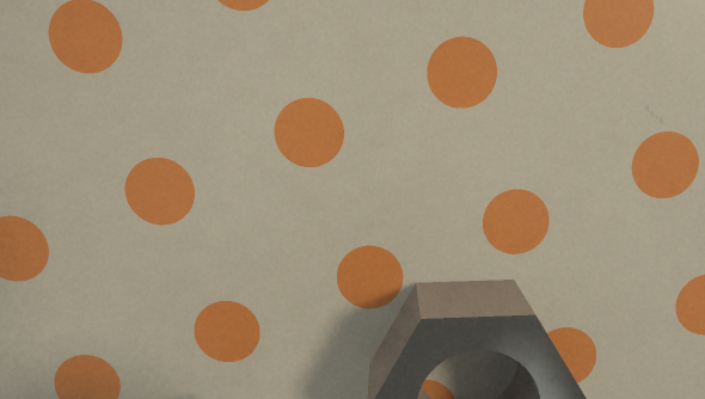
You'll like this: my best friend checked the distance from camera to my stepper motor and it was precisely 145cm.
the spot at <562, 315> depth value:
13cm
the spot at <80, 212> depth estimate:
14cm
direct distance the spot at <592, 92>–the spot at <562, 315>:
5cm
